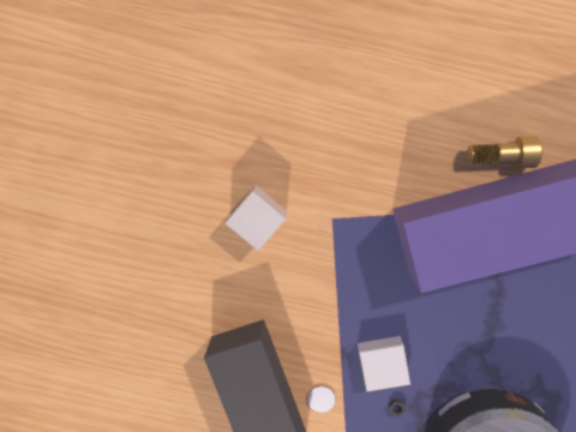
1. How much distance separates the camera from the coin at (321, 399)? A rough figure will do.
Approximately 0.42 meters.
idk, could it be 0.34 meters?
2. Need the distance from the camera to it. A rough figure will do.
Approximately 0.42 meters.
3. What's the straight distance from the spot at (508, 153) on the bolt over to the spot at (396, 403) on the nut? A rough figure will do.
Approximately 0.17 meters.
